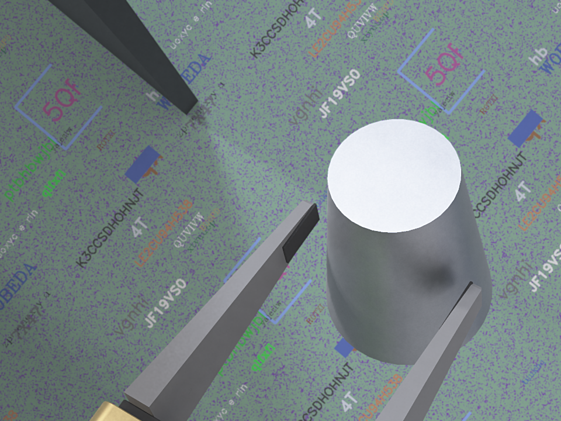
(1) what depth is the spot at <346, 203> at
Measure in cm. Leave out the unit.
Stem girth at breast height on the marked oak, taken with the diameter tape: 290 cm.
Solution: 54.9
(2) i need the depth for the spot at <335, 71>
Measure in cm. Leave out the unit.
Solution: 149.3
